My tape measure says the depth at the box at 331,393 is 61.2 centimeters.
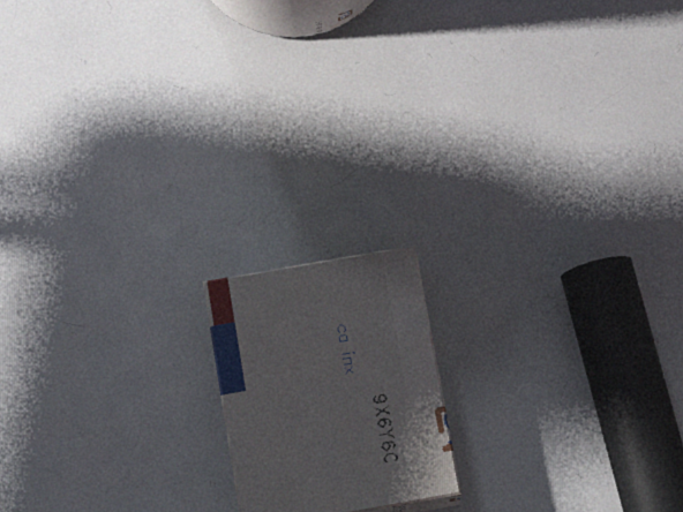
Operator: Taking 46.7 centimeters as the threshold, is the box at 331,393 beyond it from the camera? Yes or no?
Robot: yes
